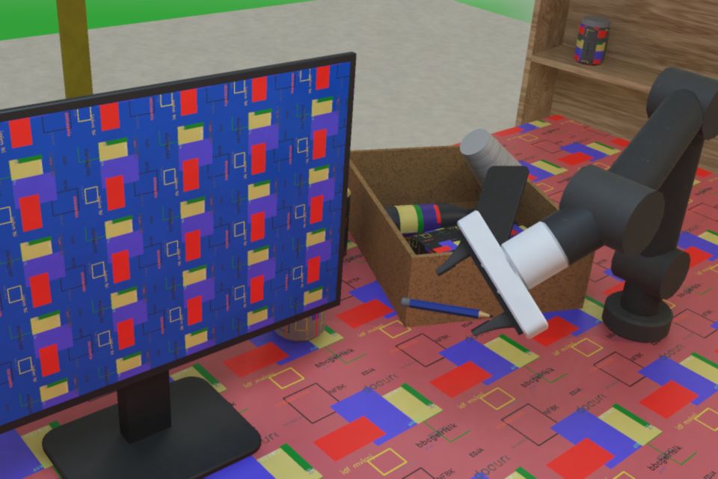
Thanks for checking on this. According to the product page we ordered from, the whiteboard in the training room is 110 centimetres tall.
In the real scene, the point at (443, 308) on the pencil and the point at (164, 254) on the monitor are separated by 31.4 centimetres, point to point.
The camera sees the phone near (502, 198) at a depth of 139.5 centimetres.
